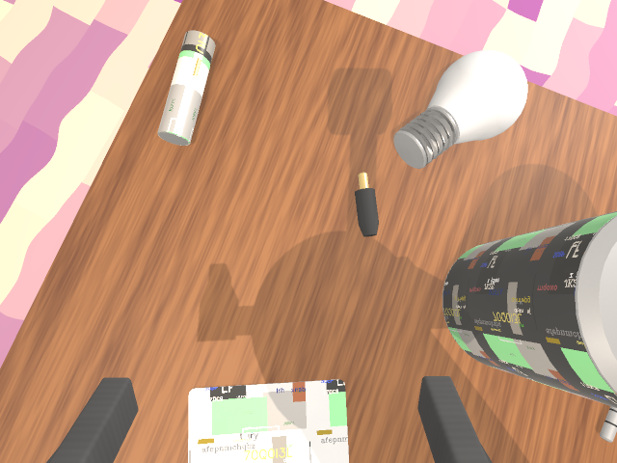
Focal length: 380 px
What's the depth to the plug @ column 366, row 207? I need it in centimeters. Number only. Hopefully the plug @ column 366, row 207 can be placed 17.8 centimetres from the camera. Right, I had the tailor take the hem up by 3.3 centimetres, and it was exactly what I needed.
22.2
